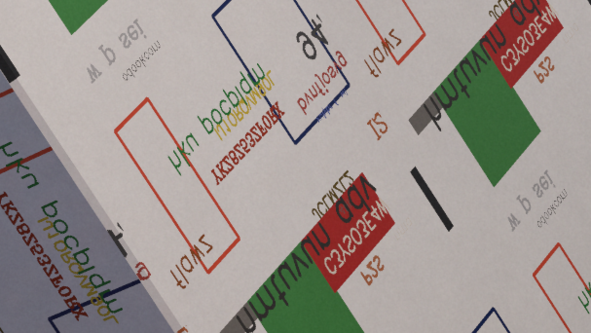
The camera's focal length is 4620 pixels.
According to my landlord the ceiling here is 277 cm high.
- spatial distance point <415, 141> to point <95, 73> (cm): 6.1
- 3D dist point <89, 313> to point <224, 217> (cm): 2.2
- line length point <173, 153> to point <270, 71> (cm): 2.5
